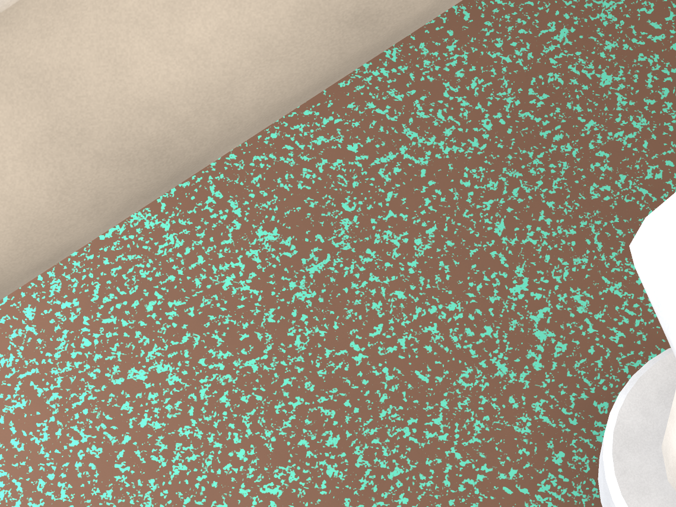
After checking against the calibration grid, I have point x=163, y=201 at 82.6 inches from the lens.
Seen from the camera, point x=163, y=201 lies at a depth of 82.6 inches.
